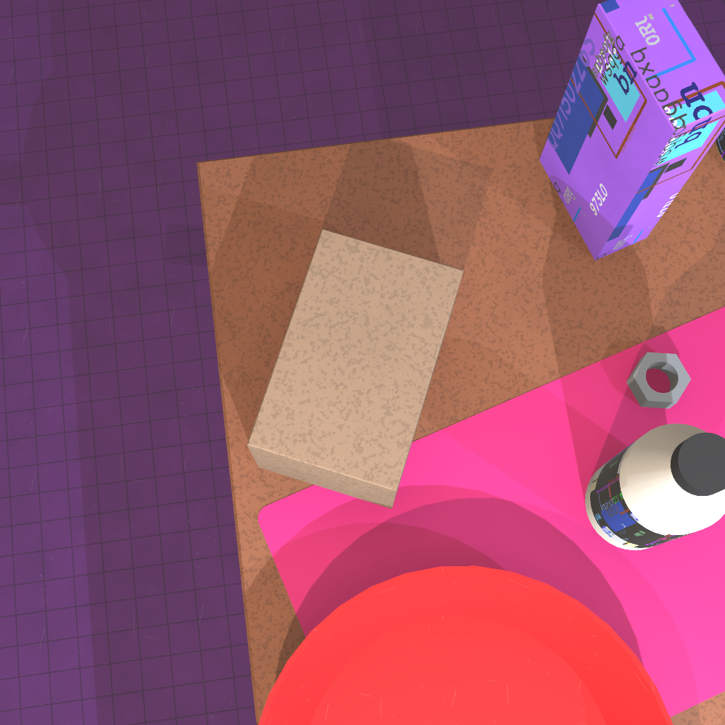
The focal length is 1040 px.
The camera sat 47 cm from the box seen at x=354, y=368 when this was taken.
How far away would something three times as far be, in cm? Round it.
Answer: 141
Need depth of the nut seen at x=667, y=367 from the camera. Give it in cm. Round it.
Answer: 52
